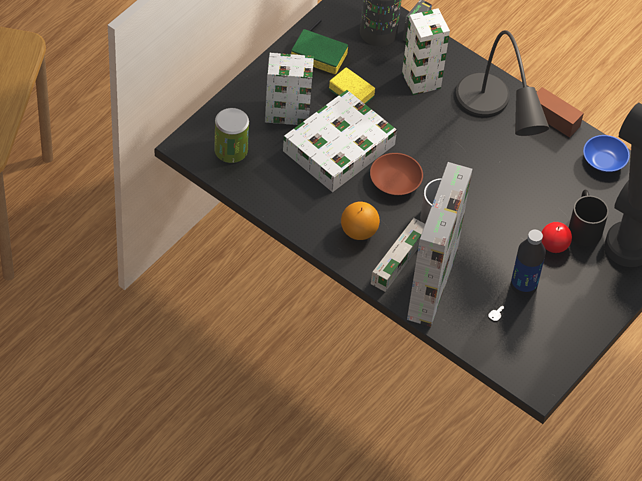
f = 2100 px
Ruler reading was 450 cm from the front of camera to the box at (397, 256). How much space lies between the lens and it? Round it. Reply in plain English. It's 450 cm away.
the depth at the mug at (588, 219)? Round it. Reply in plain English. 464 cm from the camera.
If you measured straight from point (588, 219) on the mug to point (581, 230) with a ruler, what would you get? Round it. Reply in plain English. I get 8 cm.
